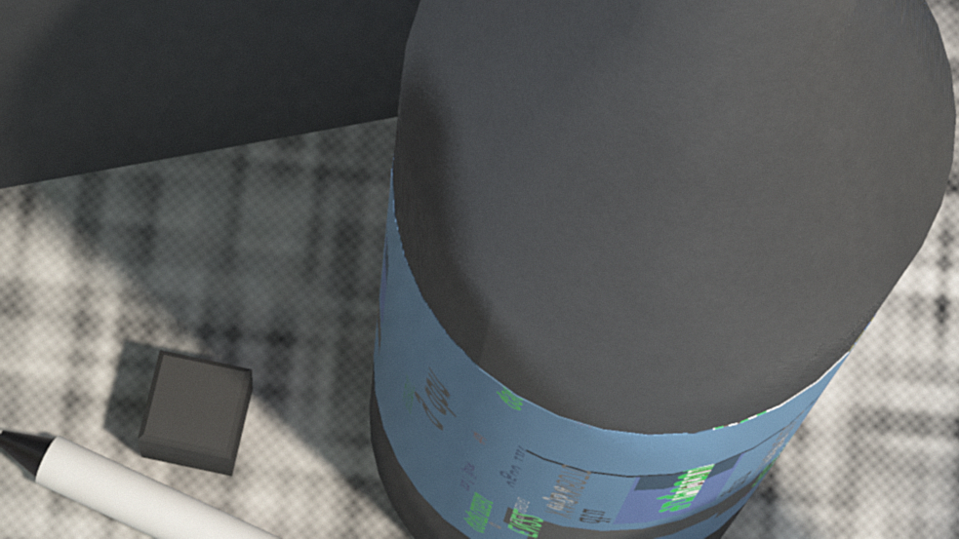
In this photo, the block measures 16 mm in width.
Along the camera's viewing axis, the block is 497 mm out.
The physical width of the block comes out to 16 mm.
